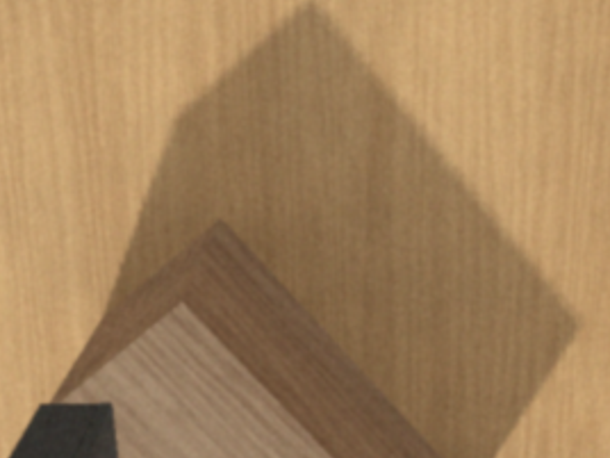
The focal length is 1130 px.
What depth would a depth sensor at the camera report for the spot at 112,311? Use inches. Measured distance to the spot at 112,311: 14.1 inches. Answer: 14.1 inches
